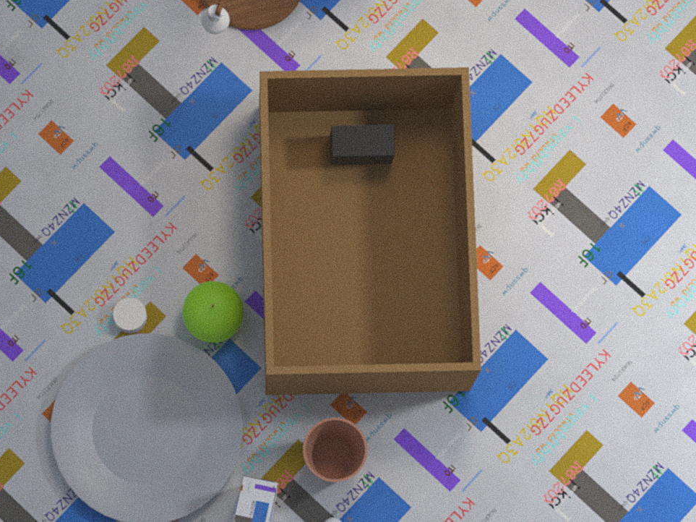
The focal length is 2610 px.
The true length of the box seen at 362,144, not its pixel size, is 0.08 meters.
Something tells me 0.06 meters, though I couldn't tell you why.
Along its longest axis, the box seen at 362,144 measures 0.08 meters.
